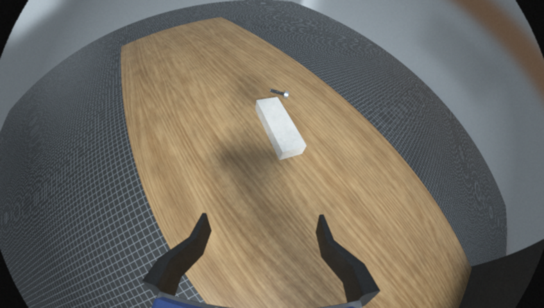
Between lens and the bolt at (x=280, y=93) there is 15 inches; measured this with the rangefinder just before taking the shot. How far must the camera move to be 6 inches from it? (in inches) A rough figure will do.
9 inches
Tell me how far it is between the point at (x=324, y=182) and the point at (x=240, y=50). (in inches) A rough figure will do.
18 inches
